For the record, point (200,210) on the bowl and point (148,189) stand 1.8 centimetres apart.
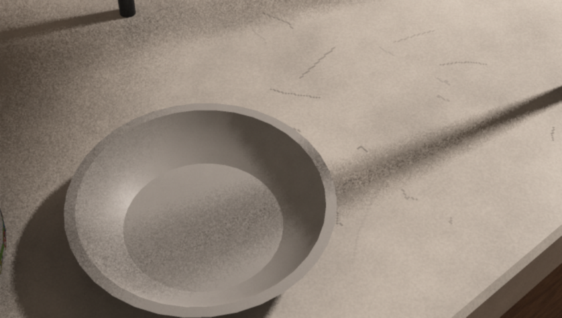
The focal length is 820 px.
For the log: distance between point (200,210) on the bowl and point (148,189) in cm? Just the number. 1.8
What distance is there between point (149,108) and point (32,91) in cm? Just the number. 4.1
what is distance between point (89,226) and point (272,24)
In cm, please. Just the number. 11.6
